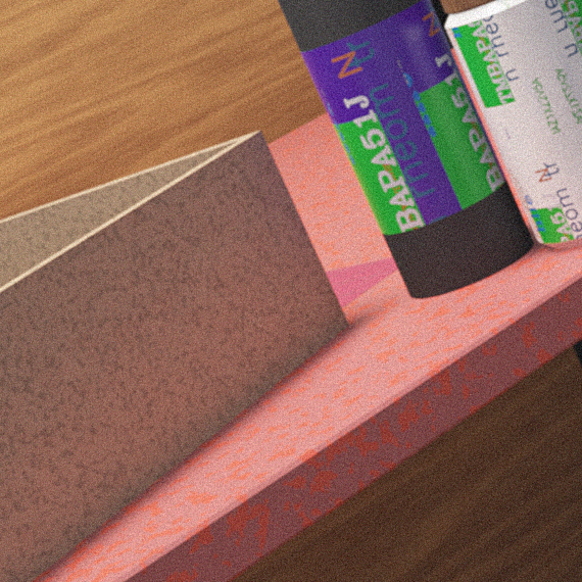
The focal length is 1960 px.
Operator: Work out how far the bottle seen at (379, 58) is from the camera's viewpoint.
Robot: approximately 1034 millimeters
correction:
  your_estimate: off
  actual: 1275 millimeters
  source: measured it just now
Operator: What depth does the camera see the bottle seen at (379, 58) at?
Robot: 1275 millimeters
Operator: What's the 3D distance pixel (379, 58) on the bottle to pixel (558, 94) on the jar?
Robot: approximately 121 millimeters
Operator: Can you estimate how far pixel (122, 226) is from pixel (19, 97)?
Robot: approximately 1142 millimeters
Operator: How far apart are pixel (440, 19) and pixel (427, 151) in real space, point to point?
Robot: approximately 1774 millimeters
